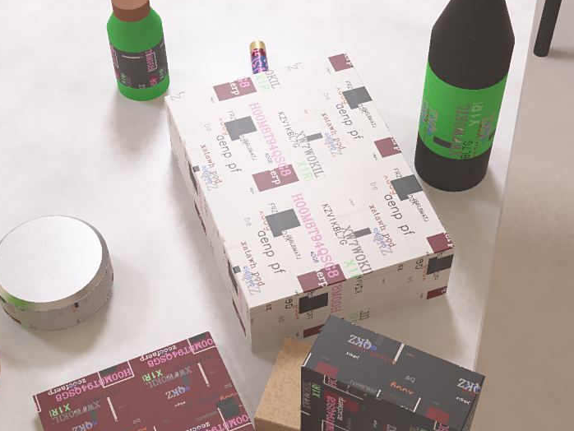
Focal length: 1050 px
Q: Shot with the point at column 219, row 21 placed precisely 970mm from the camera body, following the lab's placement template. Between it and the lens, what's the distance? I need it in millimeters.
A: 970
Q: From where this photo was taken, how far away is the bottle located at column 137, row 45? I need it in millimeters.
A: 859
